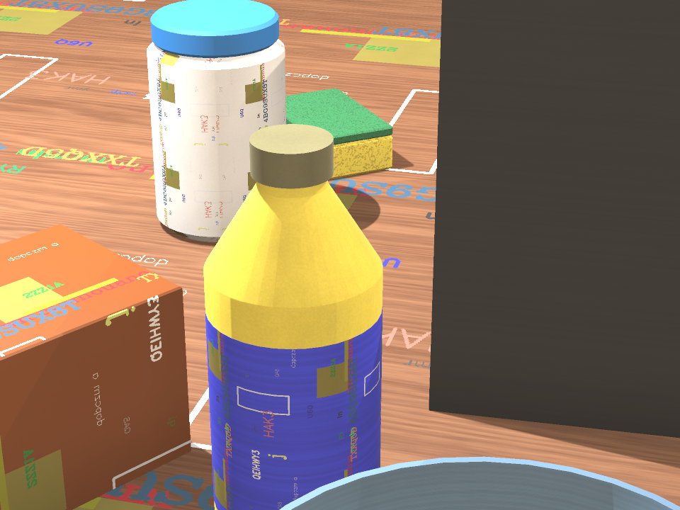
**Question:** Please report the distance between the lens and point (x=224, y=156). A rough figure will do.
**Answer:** approx. 79 cm

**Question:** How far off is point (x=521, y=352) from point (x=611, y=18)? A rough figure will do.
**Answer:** approx. 16 cm

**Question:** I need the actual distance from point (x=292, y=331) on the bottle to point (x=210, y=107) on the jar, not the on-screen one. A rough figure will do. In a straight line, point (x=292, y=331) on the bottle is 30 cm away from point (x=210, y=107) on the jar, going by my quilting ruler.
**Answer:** 30 cm

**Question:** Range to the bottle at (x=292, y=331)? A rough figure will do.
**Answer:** approx. 49 cm

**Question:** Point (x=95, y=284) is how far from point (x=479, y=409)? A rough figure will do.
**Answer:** approx. 18 cm

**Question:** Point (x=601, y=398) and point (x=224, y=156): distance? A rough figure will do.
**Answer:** approx. 27 cm

